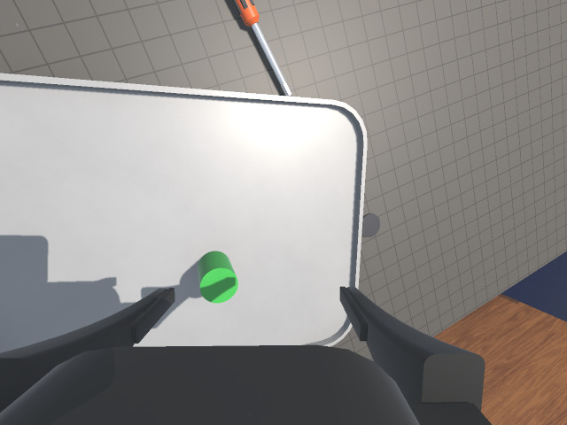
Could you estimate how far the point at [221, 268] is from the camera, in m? 0.201 m
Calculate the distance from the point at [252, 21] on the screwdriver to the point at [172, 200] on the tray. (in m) 0.147 m
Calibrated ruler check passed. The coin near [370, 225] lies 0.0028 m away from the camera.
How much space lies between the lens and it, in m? I think there's been a mix-up: it looks like 0.286 m, not 0.0028 m.
